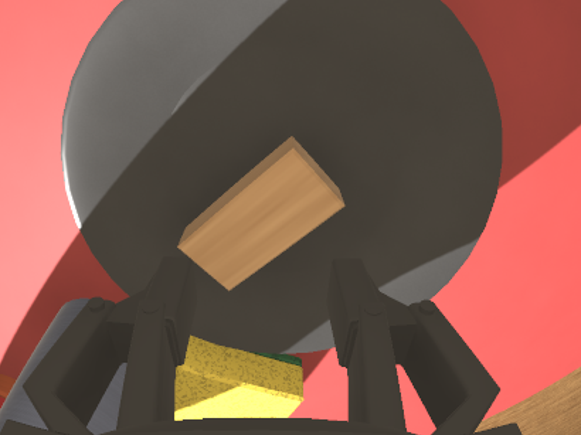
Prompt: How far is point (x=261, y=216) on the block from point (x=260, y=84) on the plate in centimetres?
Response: 5.1

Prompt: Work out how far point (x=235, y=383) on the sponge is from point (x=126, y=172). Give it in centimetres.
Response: 11.9

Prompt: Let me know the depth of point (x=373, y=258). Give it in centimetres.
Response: 17.1

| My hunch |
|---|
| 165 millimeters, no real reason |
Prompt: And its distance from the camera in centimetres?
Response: 17.1

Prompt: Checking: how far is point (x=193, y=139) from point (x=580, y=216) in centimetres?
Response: 21.7

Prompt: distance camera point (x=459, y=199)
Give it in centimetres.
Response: 14.8

